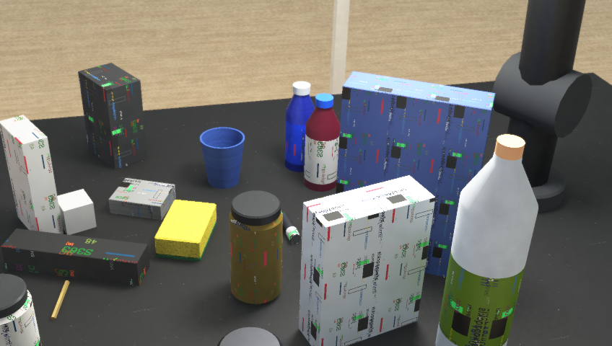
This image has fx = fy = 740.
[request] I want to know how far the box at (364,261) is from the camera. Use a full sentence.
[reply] The camera is separated from the box at (364,261) by 90 cm.
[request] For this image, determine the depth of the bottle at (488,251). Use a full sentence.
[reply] Measured from the camera, the bottle at (488,251) is 83 cm away.
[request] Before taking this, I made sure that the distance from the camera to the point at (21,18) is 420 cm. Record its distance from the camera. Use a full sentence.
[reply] The camera is separated from the point at (21,18) by 420 cm.
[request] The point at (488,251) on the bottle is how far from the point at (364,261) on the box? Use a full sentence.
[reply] As the crow flies, the point at (364,261) on the box to the point at (488,251) on the bottle is 16 cm.
